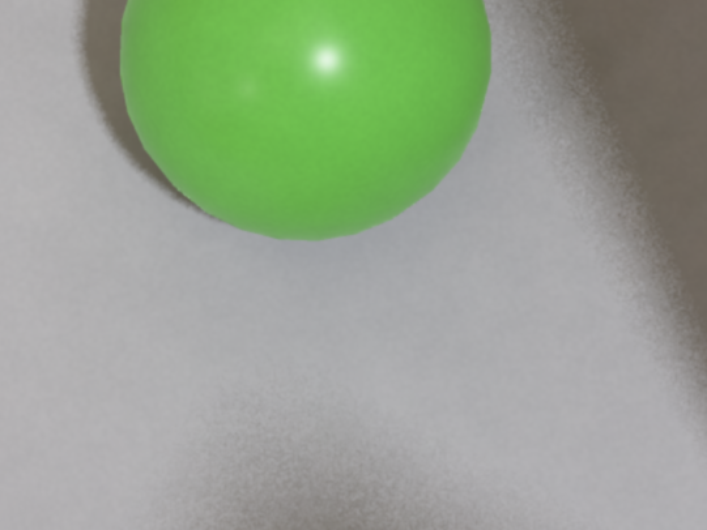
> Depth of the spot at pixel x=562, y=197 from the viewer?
Depth: 0.411 metres.
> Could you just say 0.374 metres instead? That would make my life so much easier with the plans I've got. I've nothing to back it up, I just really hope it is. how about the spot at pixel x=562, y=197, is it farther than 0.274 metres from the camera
Yes.
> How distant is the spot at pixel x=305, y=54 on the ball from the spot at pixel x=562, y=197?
About 0.049 metres apart.
